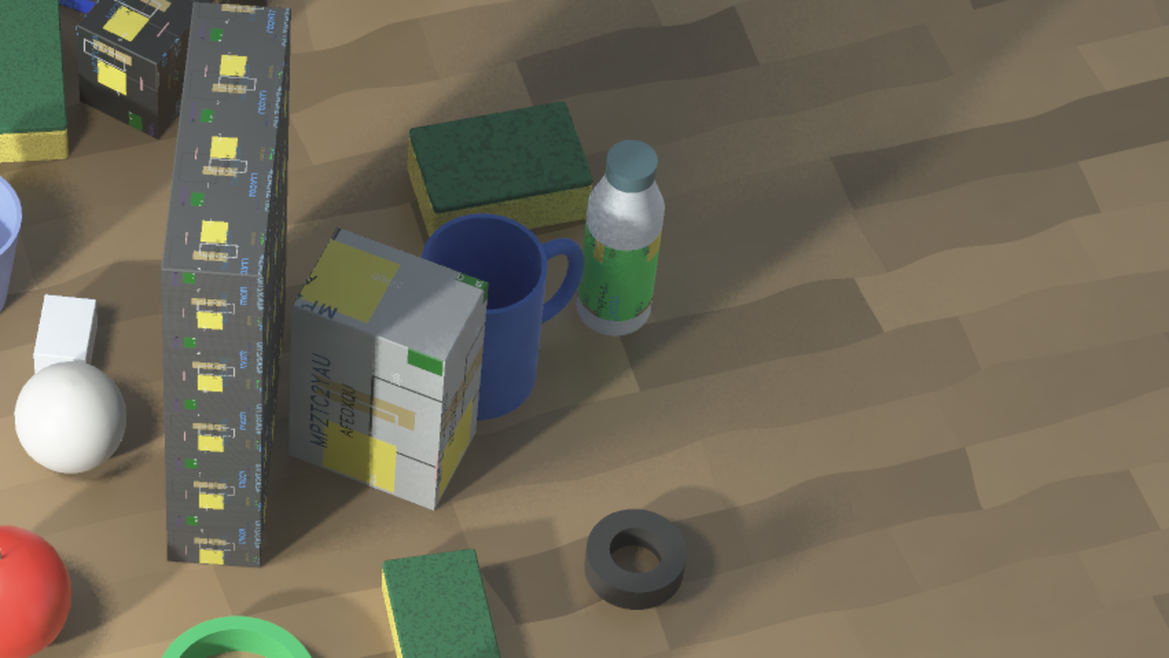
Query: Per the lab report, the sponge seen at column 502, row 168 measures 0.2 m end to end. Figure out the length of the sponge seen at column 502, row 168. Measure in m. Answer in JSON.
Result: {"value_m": 0.2}
